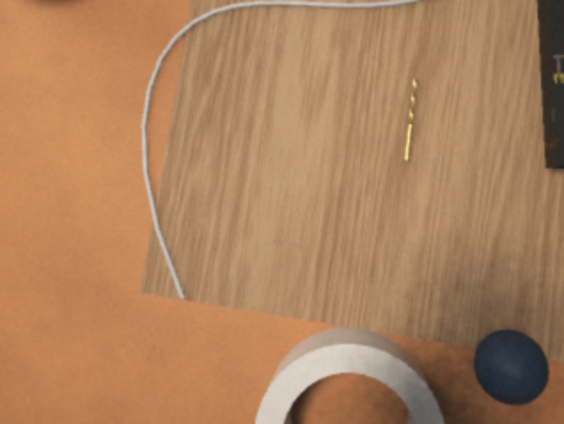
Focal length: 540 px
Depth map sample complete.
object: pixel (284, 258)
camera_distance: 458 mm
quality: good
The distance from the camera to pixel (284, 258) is 458 mm.
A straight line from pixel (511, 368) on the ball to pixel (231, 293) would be 225 mm long.
